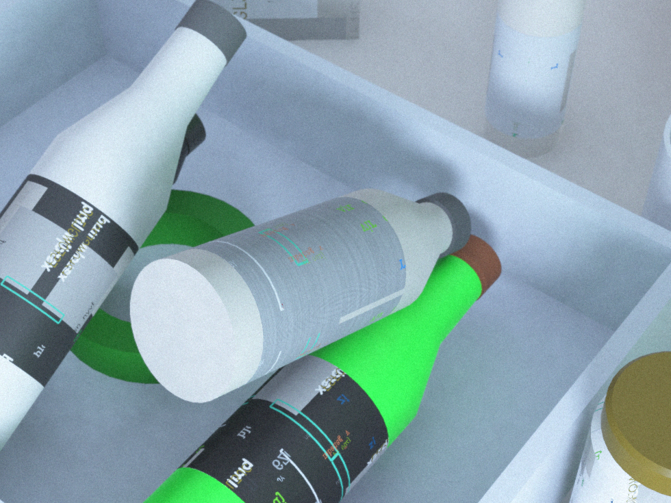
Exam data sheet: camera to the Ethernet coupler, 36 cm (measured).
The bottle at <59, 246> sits 53.8 cm from the camera.
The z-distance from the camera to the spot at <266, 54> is 68.1 cm.
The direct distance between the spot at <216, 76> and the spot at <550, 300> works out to 20.8 cm.
